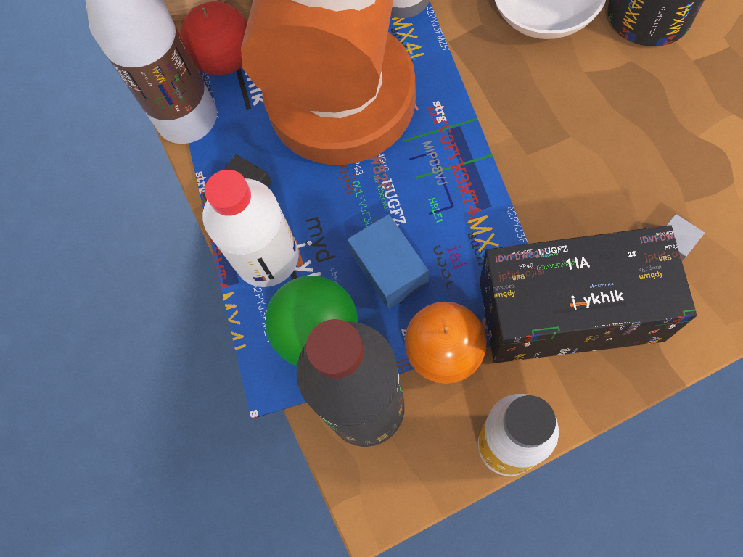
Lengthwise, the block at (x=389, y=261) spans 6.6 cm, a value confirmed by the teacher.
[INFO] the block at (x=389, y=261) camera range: 56.1 cm.
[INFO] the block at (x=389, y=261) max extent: 6.6 cm.
